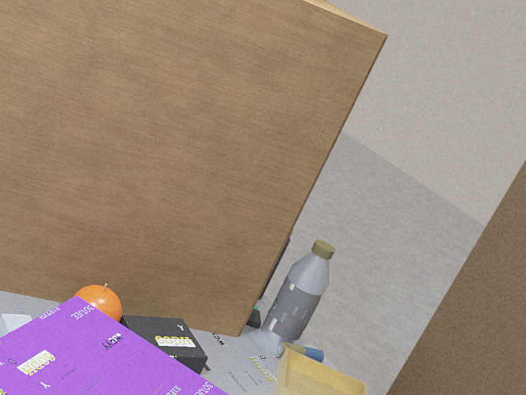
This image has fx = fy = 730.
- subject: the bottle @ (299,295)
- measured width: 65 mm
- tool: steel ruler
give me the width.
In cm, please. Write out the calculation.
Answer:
Real size: about 6.5 cm (as stated)
There's nothing to calculate: the width is 6.5 cm.
